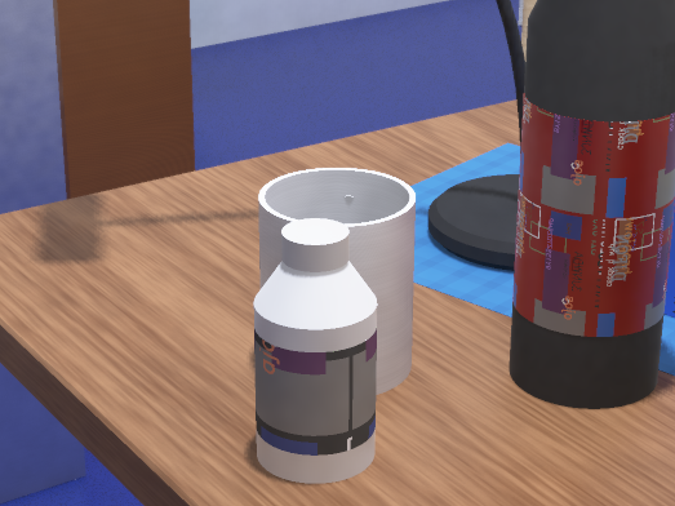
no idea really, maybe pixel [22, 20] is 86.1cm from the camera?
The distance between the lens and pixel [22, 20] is 217.6cm.
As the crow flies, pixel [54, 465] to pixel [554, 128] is 180.4cm.
